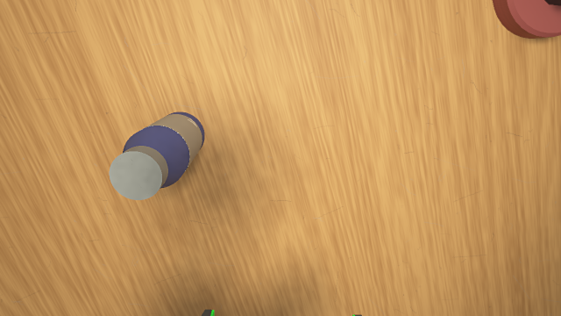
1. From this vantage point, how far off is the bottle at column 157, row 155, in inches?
7.8 inches
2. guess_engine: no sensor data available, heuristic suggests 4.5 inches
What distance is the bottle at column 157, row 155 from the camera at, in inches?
7.8 inches
